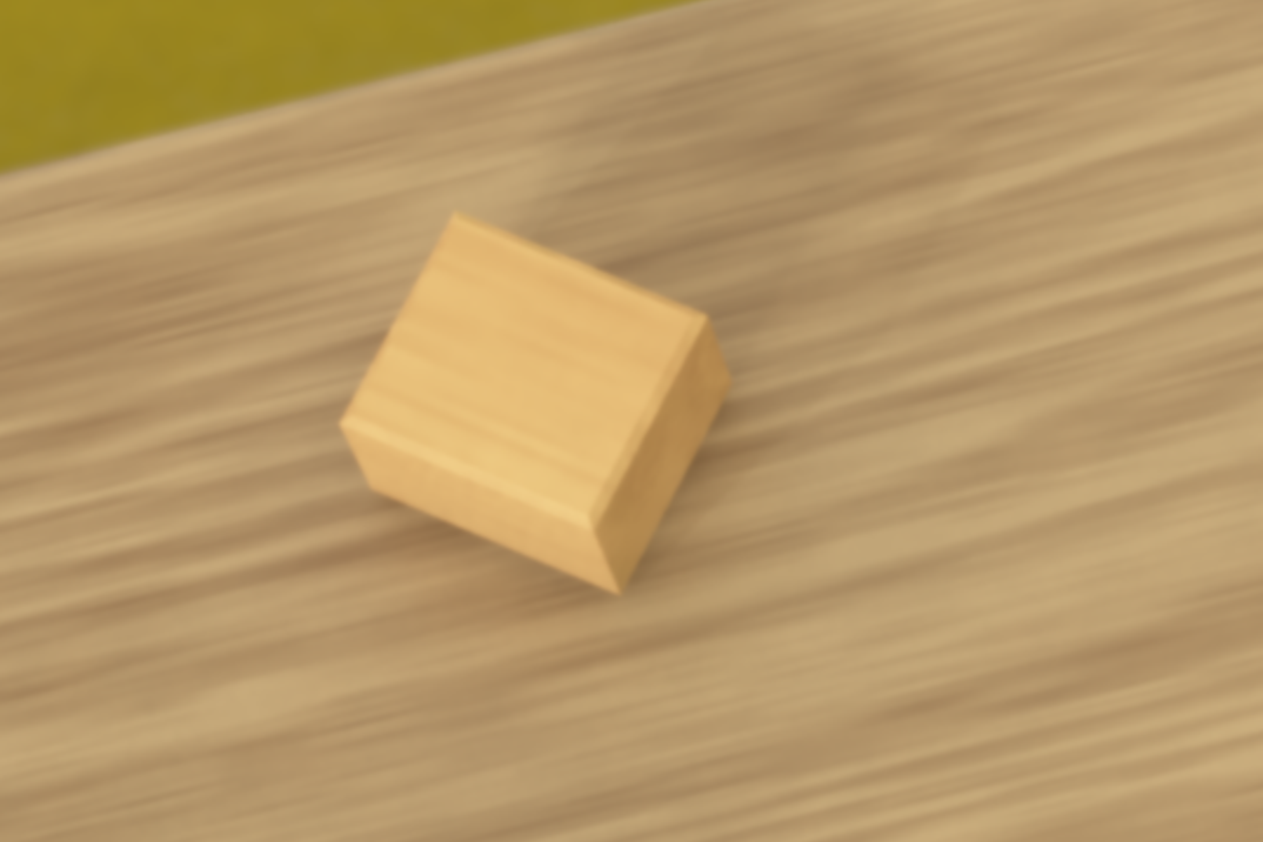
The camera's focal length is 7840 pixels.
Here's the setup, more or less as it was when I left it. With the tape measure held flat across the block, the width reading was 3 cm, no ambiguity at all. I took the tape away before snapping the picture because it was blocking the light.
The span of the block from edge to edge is 3 cm.
